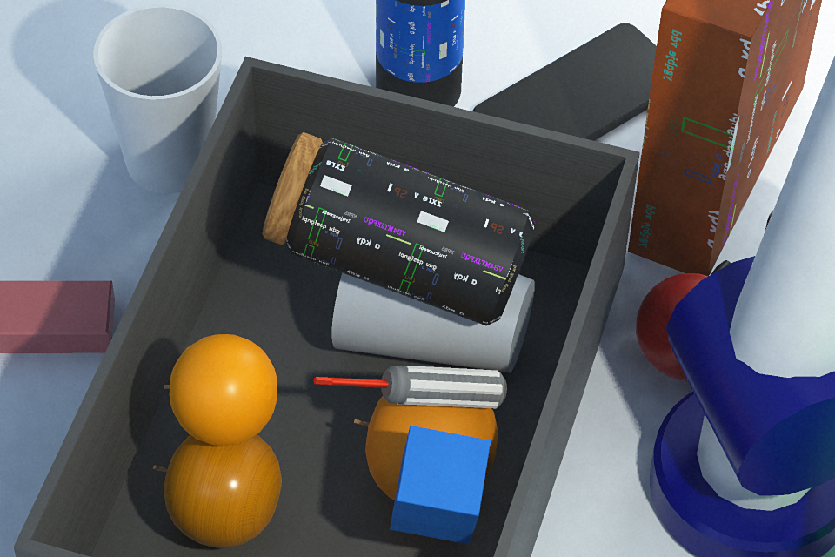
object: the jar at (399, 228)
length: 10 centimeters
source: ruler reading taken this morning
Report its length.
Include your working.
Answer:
True size ≈ 10.0 cm (from the question)
Answer: 10.0 cm
